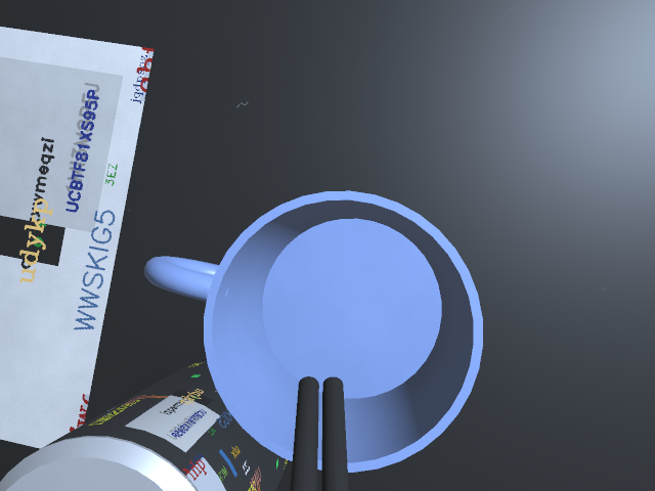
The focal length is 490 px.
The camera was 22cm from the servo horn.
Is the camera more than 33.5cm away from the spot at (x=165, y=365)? no
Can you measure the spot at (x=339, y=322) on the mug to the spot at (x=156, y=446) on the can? Roughly 11.1cm.
